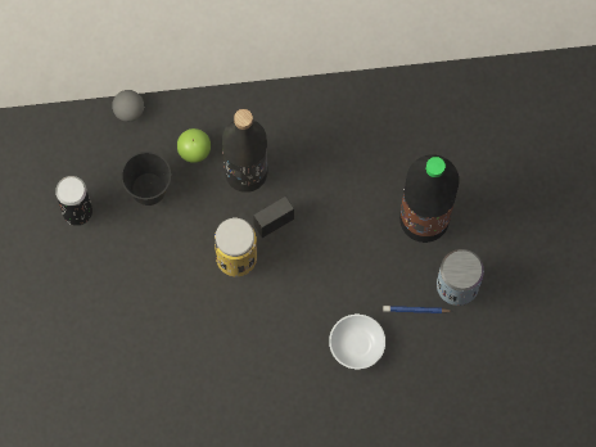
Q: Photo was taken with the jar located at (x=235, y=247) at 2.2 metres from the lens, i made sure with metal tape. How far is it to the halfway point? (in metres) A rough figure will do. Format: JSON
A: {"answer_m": 1.1}
